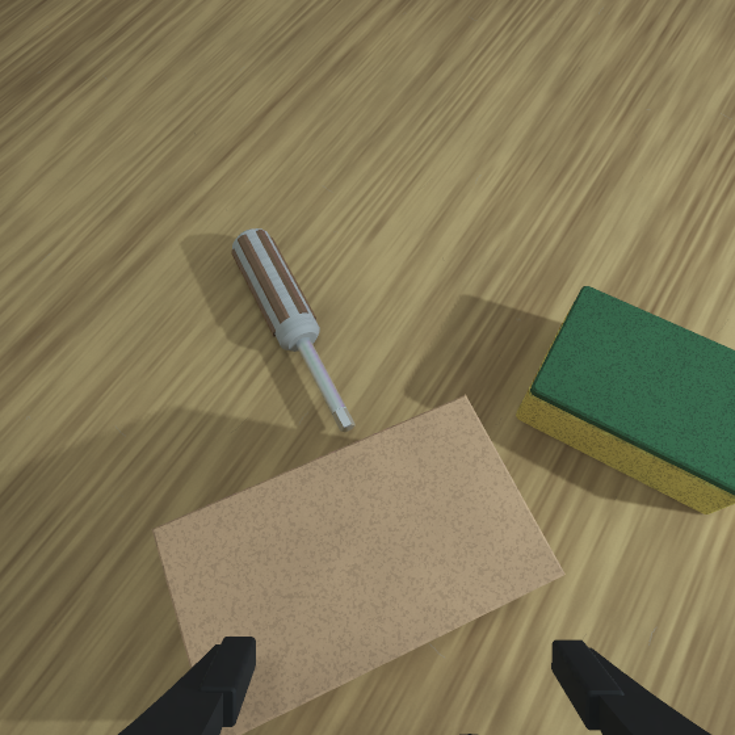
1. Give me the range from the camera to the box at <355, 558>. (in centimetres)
19.6 cm
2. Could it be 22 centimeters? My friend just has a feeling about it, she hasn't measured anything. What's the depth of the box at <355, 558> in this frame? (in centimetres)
19.6 cm
